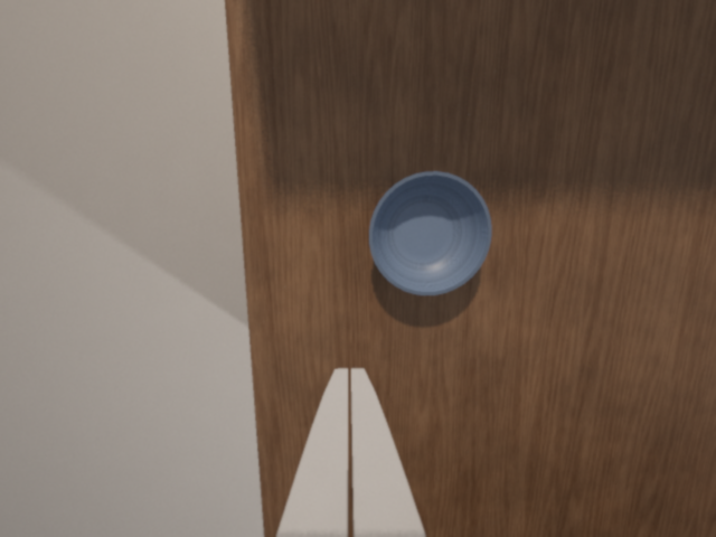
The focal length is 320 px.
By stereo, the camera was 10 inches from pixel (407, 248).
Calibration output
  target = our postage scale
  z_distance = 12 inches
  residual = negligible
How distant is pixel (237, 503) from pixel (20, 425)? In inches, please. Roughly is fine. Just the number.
30
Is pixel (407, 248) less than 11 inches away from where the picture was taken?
Yes.
